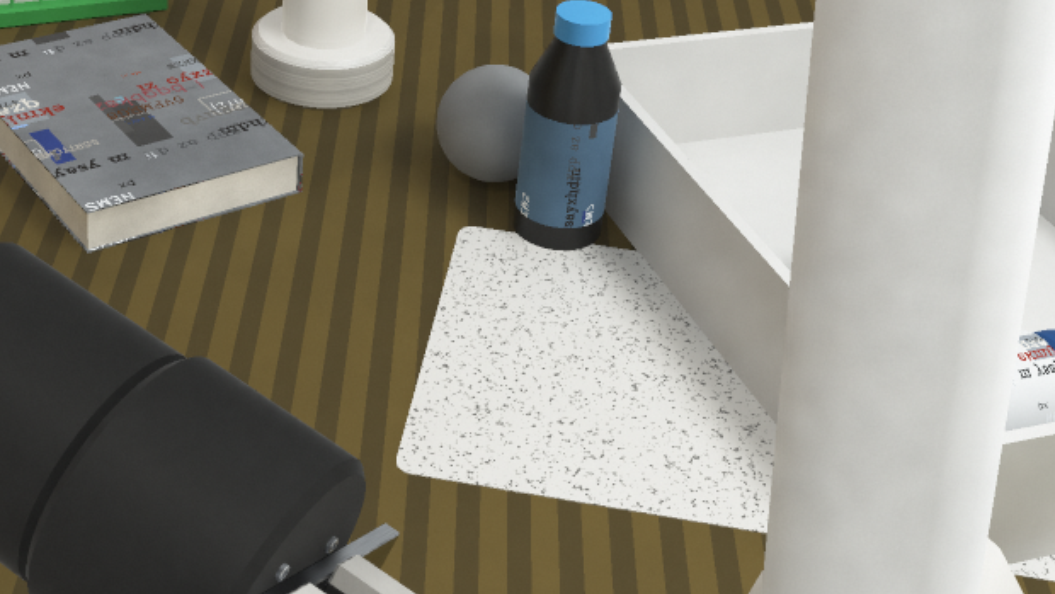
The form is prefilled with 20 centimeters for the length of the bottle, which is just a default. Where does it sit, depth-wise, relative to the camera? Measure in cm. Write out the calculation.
Physical span ≈ 14.2 cm
Opposite edges: (554, 249), (585, 1)
Span in the image = √((585 - 554)² + (249 - 1)²) = 250 px
Focal length ≈ 1850 px
Distance = focal length · physical span / span in the image = 1850 · 14.2 / 250 = 105.1 cm
